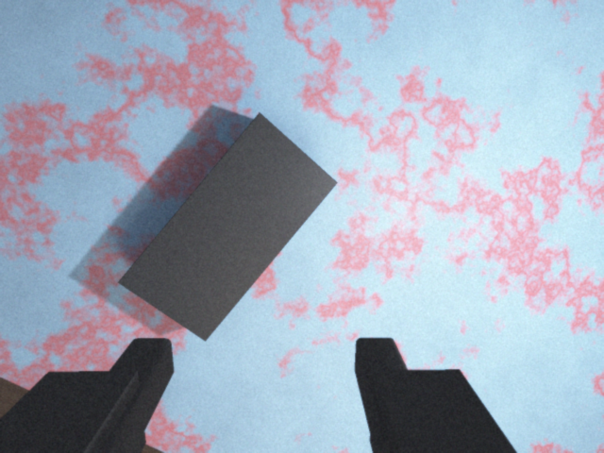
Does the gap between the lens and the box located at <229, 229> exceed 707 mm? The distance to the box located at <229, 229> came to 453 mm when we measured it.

no

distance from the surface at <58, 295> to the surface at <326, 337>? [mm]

388

